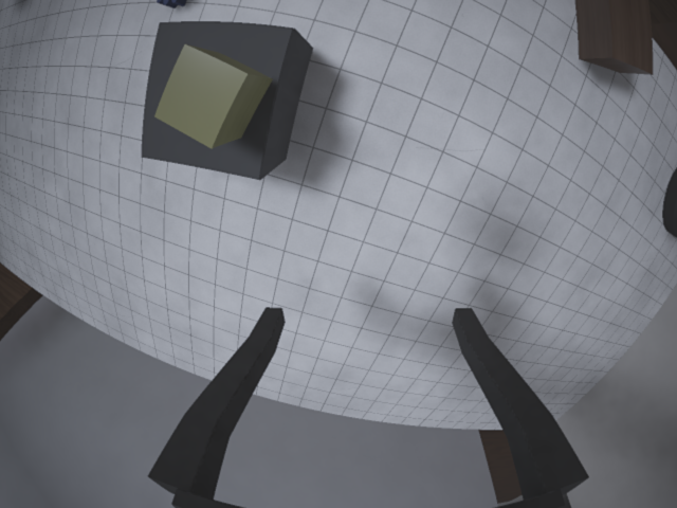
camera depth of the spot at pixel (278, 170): 7.5 inches.
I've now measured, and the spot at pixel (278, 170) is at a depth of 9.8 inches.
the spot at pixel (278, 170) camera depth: 9.8 inches.
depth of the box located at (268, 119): 6.4 inches.
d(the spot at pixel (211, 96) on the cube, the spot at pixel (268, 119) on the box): 1.8 inches.
